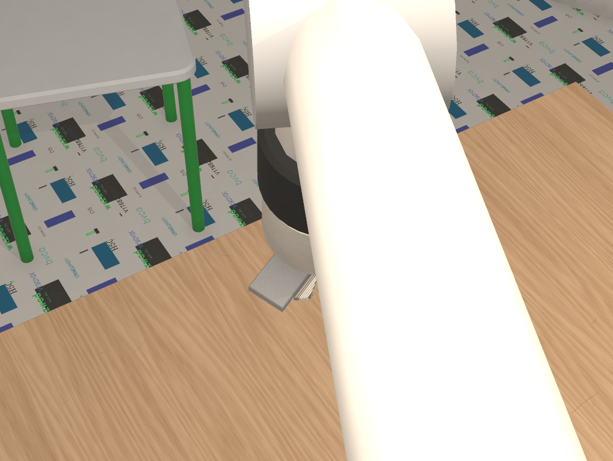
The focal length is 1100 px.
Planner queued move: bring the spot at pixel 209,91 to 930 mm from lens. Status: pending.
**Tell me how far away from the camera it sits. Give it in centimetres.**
280.3 centimeters

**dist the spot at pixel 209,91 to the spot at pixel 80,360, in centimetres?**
178.6 centimeters

